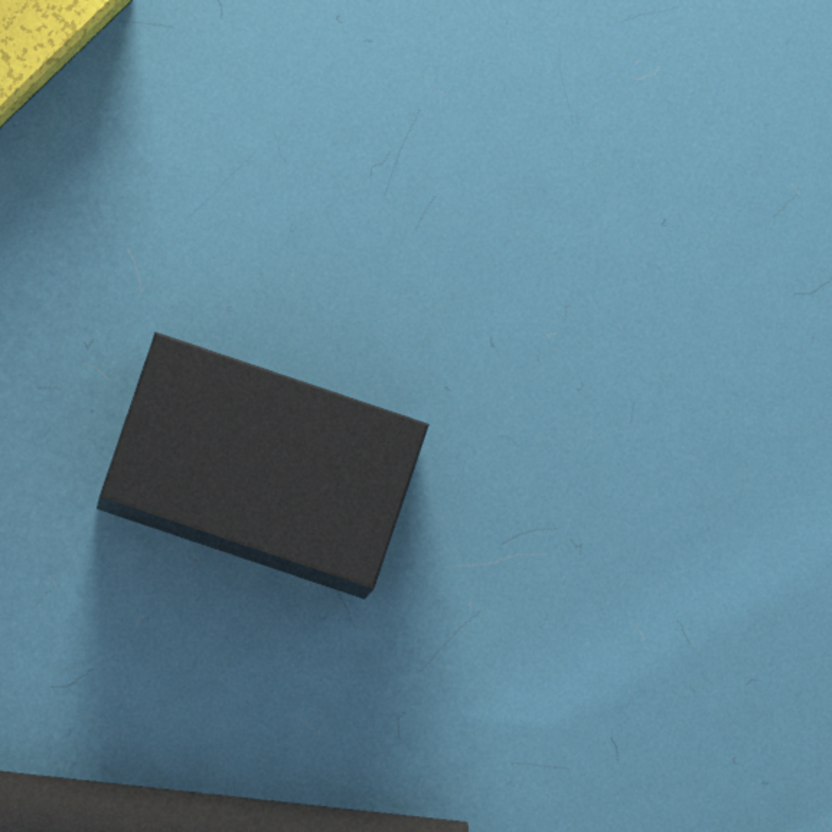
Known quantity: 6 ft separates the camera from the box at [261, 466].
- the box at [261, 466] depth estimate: 6 ft
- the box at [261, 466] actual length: 0.2 ft
